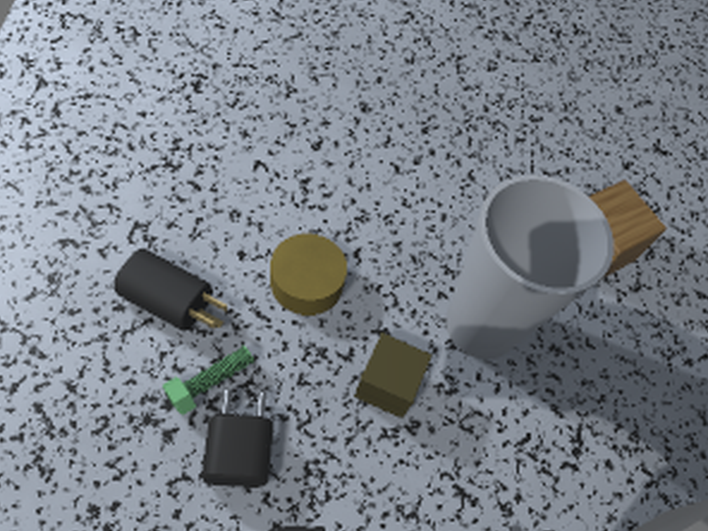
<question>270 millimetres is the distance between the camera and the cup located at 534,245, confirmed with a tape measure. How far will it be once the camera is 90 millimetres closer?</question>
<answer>180 millimetres</answer>
